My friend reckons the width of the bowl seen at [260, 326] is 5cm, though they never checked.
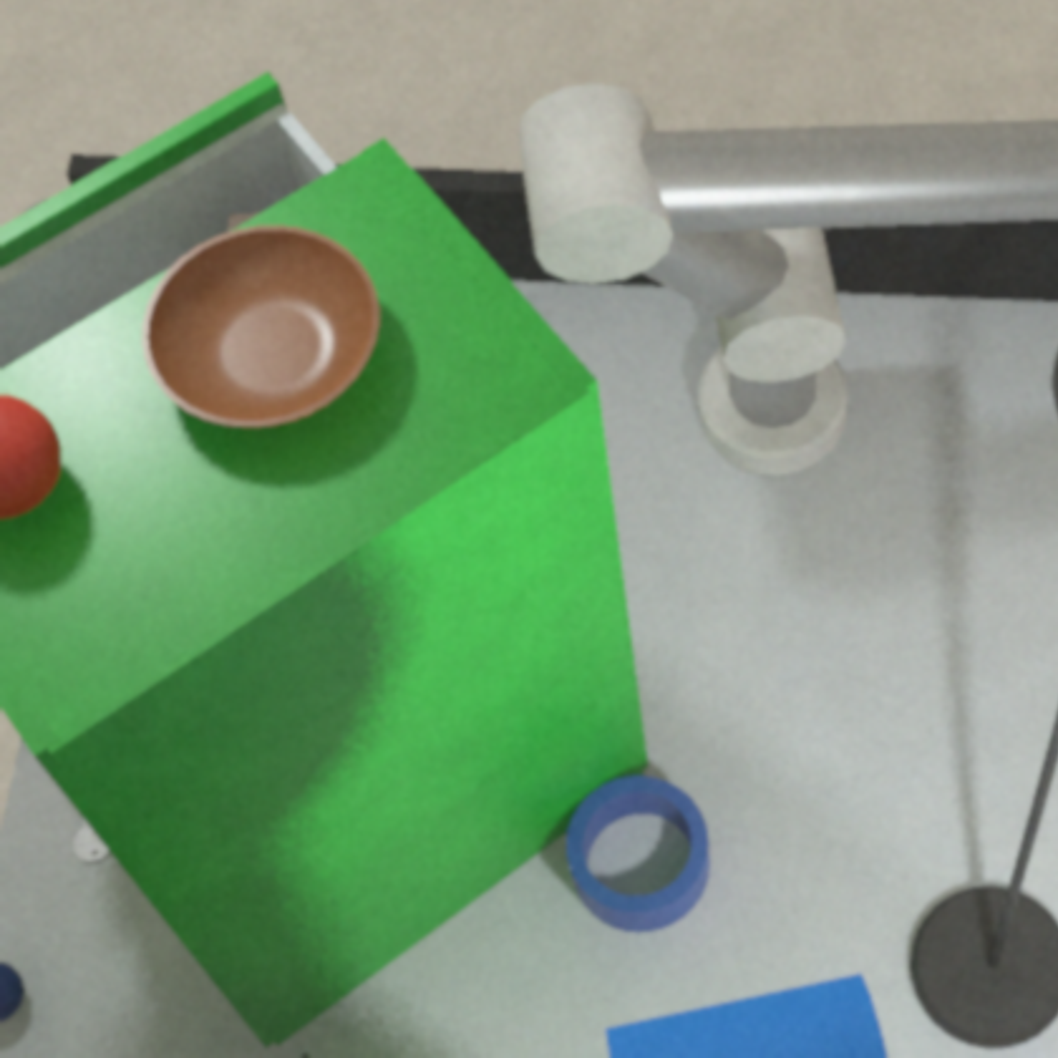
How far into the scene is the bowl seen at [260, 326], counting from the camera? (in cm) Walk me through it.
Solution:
Real span ≈ 11.4 cm
Endpoints: (181, 405), (338, 248)
Span in pixels = √((338 − 181)² + (405 − 248)²) = 222 px
Focal length ≈ 2290 px
Depth = focal length × real span ÷ span in pixels = 2290 × 11.4 ÷ 222 = 117.6 cm
